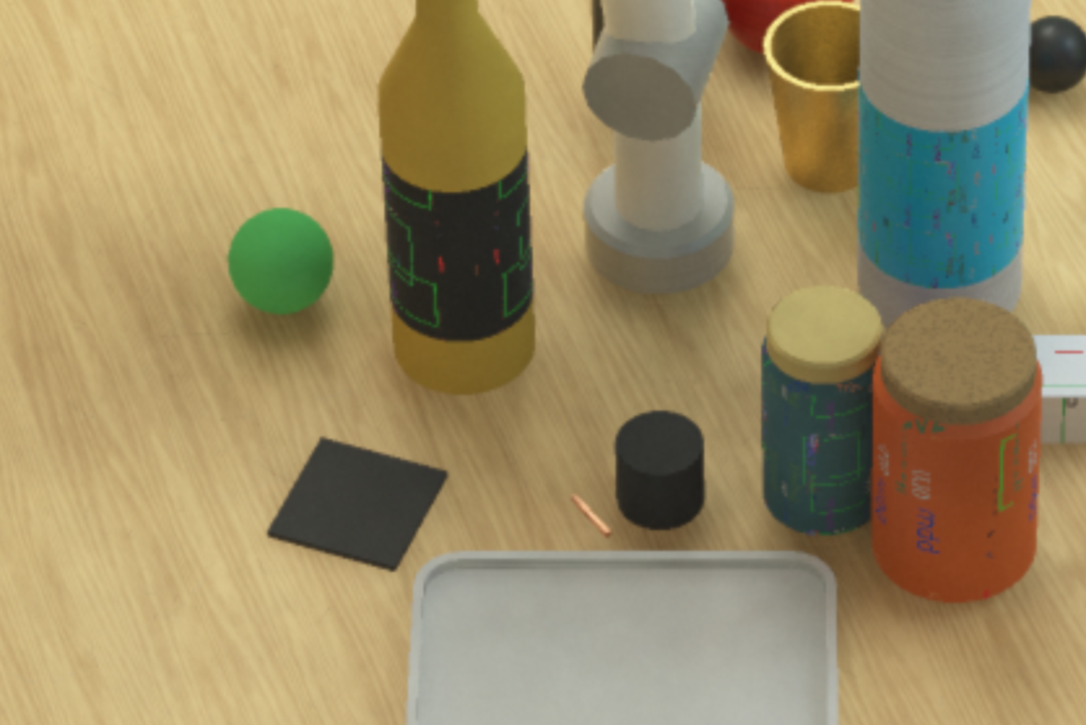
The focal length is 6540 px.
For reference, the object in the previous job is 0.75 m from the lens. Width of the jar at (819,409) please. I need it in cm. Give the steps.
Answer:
Distance from the camera ~ 331.8 cm
Edges: (762, 410), (871, 410)
Apparent size = 871 - 762 = 109 px
True size = distance from the camera * apparent size / focal length = 331.8 * 109 / 6540 = 5.5 cm
